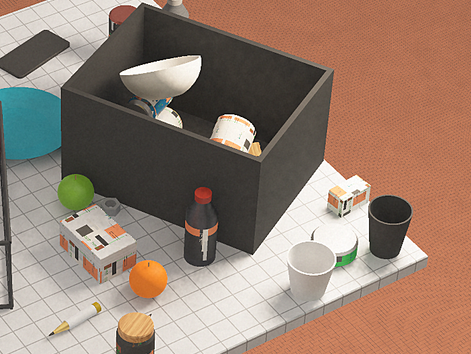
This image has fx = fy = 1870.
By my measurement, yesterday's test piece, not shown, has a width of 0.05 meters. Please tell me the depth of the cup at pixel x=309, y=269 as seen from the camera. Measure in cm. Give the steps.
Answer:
Real size ≈ 7.7 cm
Opposite edges: (288, 270), (332, 270)
Size in pixels = 332 − 288 = 44 px
Distance = focal length × real size ÷ size in pixels = 1870 × 7.7 ÷ 44 = 327.2 cm
